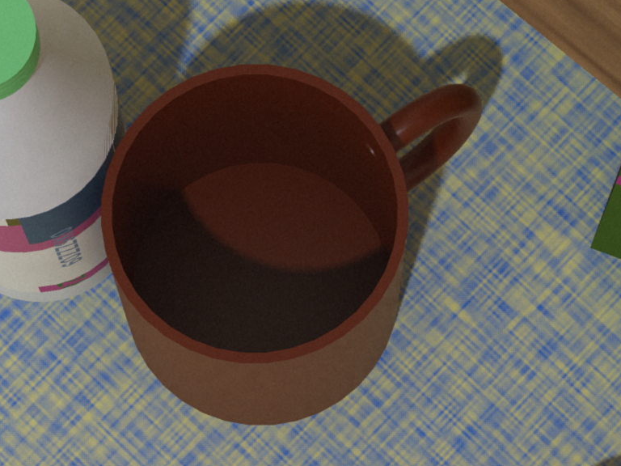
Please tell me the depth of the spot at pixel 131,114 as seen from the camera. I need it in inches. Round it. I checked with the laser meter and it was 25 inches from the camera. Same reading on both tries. 25 inches.
